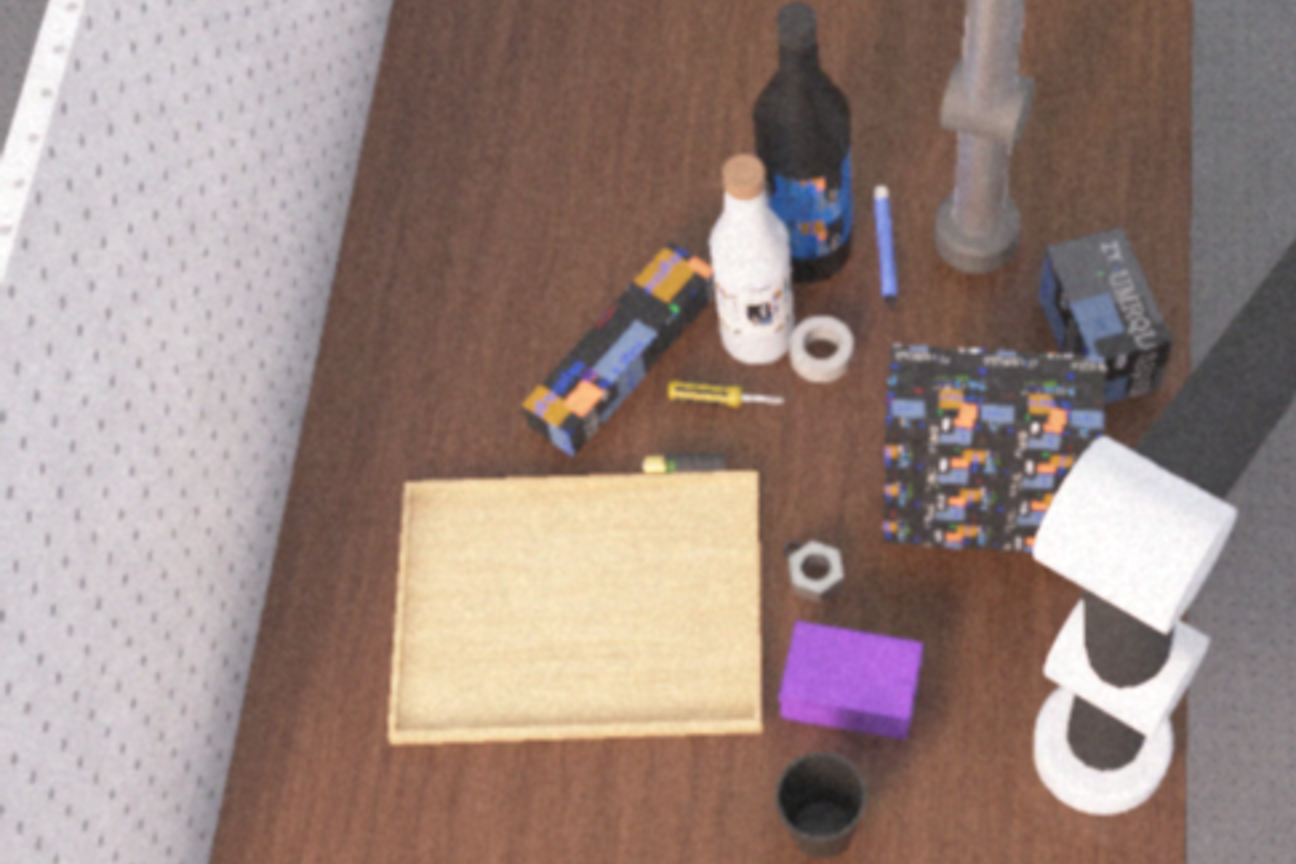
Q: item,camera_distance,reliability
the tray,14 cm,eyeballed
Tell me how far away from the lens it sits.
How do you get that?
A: Physical span ~ 28.2 cm
Endpoints: (399, 613), (759, 601)
Apparent span = sqrt((759 - 399)**2 + (613 - 601)**2) = 360 px
Focal length ~ 2160 px
Depth = focal length * physical span / apparent span = 2160 * 28.2 / 360 = 169.2 cm
